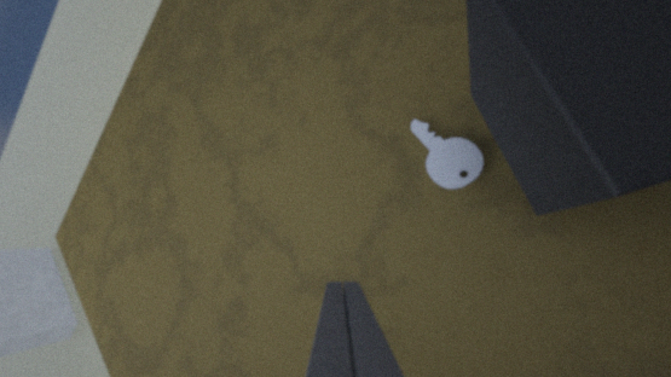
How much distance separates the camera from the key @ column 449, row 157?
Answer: 5.9 inches
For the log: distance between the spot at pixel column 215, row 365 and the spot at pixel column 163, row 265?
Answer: 4 inches
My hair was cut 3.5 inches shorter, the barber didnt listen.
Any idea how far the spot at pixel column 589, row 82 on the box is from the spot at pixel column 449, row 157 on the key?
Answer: 3.5 inches
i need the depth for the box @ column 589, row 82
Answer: 2.5 inches
